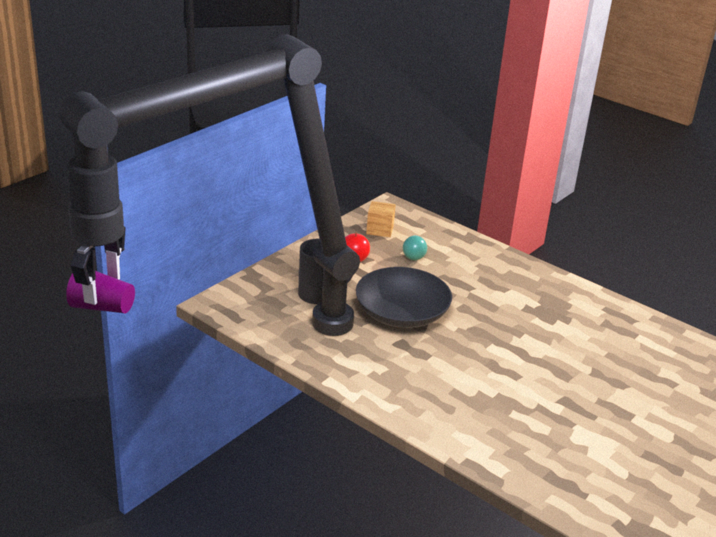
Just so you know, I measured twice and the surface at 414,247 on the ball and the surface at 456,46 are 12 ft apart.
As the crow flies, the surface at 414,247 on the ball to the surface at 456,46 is 12 ft.
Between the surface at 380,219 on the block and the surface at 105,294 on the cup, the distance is 3 ft.
